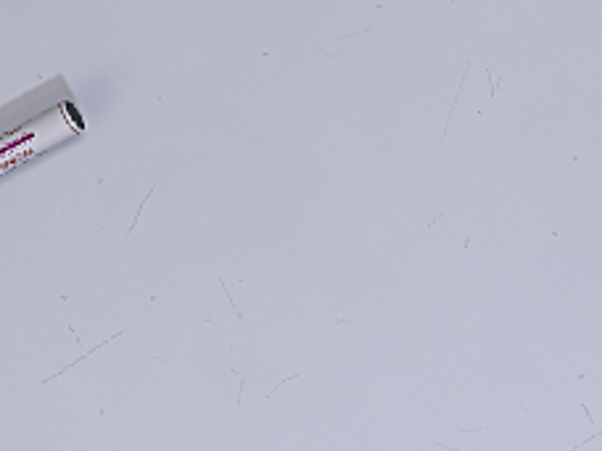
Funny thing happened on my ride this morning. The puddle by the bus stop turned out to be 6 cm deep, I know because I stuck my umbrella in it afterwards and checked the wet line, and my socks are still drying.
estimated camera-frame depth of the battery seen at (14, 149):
34 cm.
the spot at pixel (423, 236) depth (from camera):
34 cm.
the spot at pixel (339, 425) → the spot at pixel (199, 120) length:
11 cm.
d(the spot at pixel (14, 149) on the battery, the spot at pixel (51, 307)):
5 cm.
